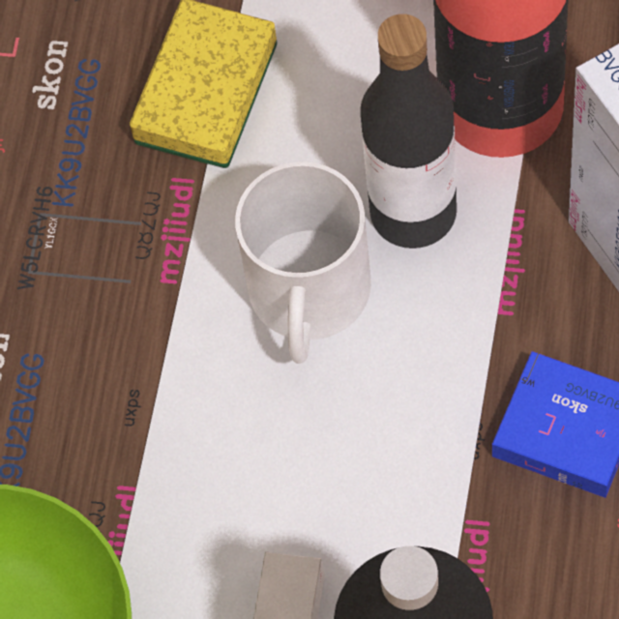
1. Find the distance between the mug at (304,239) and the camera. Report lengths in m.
1.85
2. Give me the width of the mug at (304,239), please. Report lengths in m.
0.08
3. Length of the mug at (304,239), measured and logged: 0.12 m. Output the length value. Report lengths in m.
0.12
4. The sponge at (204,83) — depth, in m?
1.84
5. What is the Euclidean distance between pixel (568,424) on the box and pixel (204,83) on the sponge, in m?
0.35
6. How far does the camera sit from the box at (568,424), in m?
1.73
